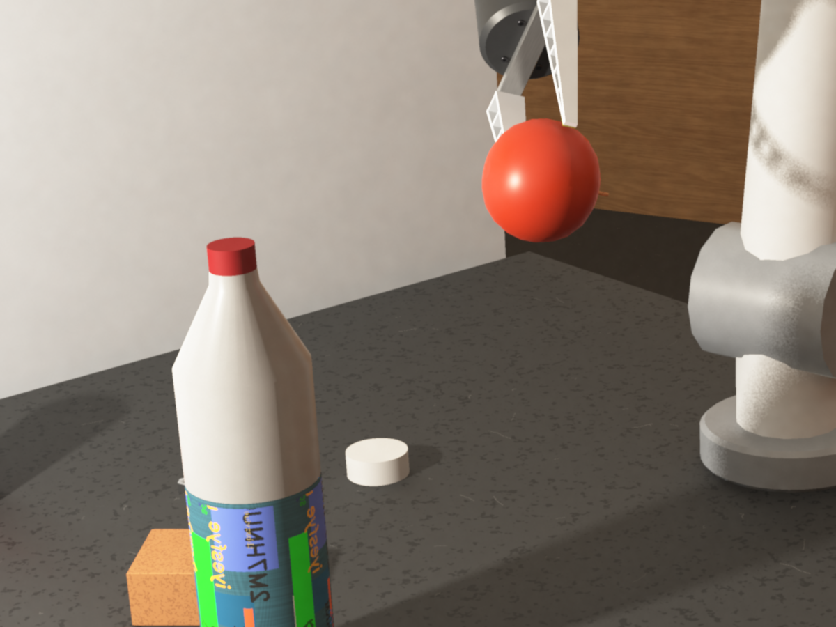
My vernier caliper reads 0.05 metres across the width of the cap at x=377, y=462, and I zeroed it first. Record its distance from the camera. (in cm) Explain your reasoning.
True size ≈ 5.0 cm (your figure)
Edge pixels: (346, 464), (408, 460)
Size in the image = √((408 - 346)² + (464 - 460)²) = 62 px
Focal length ≈ 2000 px
Distance = focal length · true size / size in the image = 2000 · 5.0 / 62 = 161.3 cm
